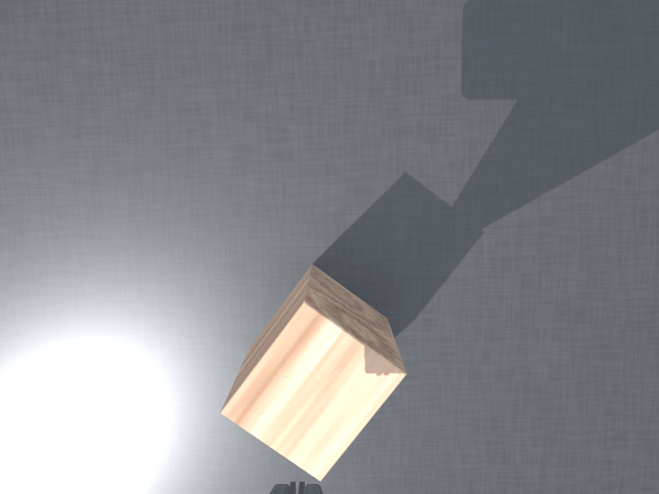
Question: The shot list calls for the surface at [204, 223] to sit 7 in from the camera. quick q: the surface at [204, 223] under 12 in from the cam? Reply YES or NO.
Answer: YES

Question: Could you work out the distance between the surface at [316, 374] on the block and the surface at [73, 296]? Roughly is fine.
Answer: ~5 in

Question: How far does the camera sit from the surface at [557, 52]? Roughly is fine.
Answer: ~9 in

